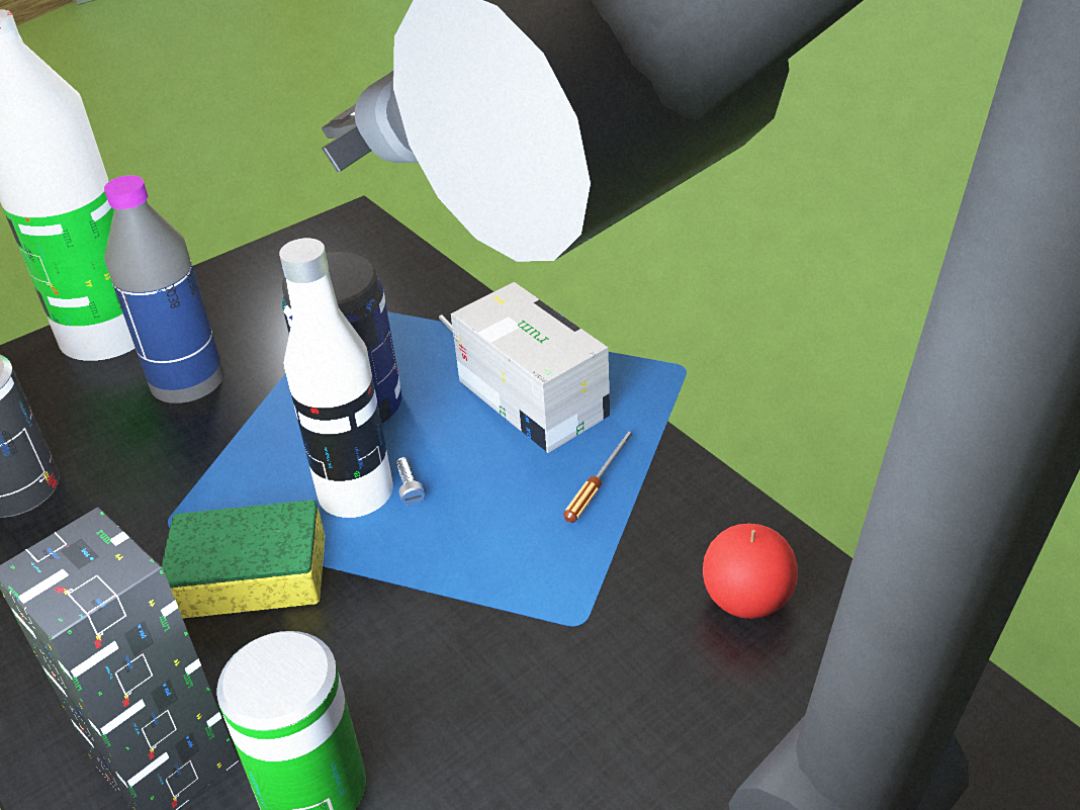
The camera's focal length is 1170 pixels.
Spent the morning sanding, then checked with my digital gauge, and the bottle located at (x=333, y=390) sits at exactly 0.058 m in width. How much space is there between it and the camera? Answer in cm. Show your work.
Real size = 5.8 cm (from the question)
Endpoints: (289, 385), (370, 369)
Size in pixels = √((370 - 289)² + (385 - 369)²) = 83 px
Depth = focal length × real size / size in pixels = 1170 × 5.8 / 83 = 81.8 cm
